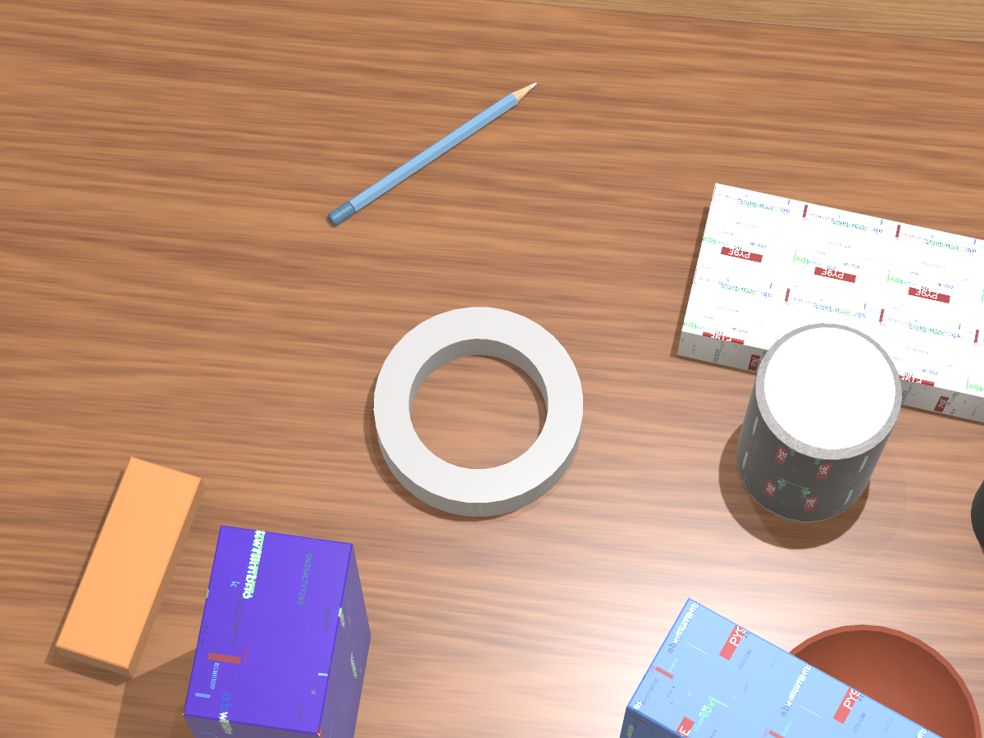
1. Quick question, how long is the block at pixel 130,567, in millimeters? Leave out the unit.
113
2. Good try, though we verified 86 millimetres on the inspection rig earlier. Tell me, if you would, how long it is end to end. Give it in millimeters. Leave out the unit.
86
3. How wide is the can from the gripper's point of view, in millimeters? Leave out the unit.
54
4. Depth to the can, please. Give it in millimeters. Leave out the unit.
883
